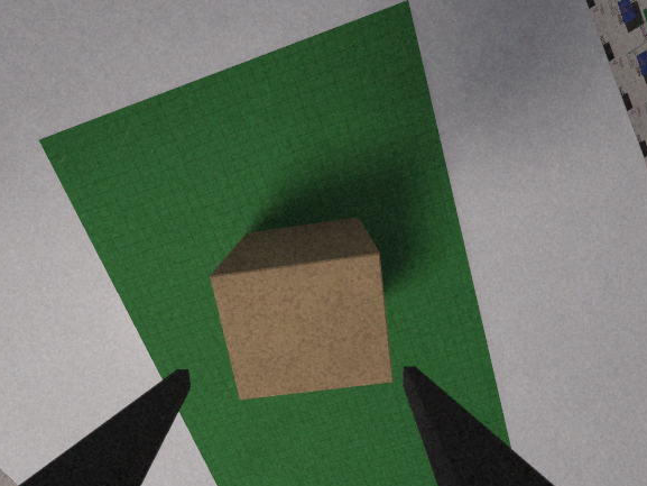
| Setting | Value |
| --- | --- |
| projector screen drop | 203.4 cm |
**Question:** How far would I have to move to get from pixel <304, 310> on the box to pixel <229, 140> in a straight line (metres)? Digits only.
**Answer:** 0.142

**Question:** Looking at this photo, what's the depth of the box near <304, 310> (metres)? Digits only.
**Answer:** 0.178

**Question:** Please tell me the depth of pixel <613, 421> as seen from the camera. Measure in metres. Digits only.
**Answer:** 0.318

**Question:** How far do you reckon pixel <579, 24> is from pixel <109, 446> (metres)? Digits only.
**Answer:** 0.336

